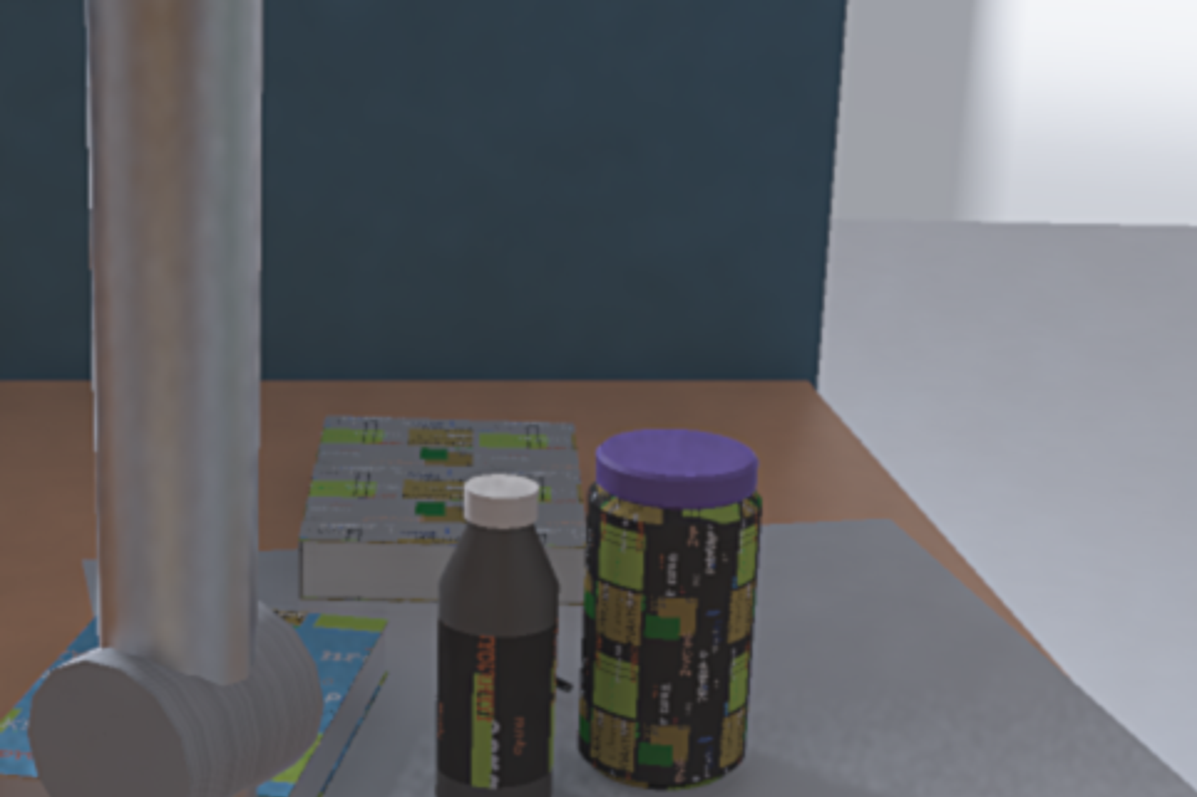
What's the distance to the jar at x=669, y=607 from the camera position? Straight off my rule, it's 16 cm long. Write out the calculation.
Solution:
True size ≈ 16.0 cm (as stated)
Edge pixels: (662, 789), (677, 431)
Apparent size = sqrt((677 - 662)^2 + (789 - 431)^2) = 358 px
Focal length ≈ 2320 px
Depth = focal length * true size / apparent size = 2320 * 16.0 / 358 = 103.7 cm
